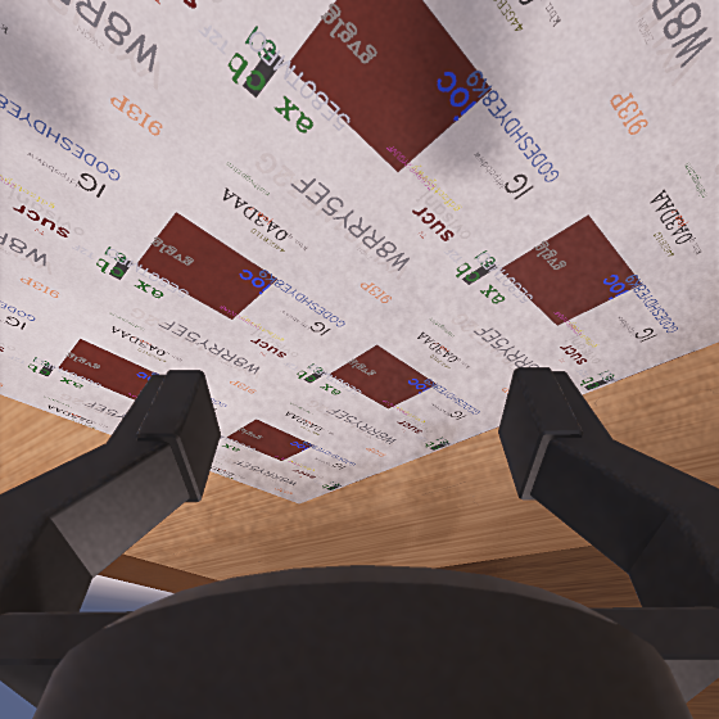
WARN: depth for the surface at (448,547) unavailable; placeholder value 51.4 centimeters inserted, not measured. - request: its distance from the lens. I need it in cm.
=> 31.7 centimeters
